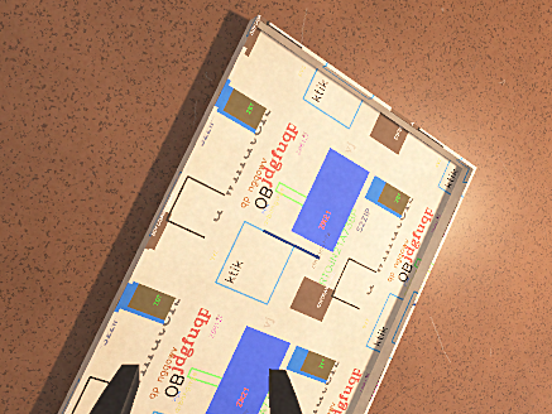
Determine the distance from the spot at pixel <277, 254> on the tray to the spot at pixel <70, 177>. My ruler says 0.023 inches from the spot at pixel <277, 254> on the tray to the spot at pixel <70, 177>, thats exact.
Roughly 4.9 inches. The 0.023 inches figure must have the wrong number or unit.
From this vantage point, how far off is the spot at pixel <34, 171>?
9.1 inches
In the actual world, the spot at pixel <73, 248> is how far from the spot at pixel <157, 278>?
1.8 inches
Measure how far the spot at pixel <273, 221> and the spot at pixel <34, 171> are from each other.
5.2 inches
